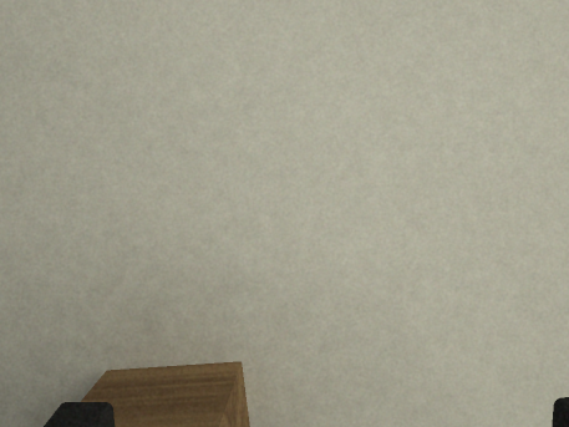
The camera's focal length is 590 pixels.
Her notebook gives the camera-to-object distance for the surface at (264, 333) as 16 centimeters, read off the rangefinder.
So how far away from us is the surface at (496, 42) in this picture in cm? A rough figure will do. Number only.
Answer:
14
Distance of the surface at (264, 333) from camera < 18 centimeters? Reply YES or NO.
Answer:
YES
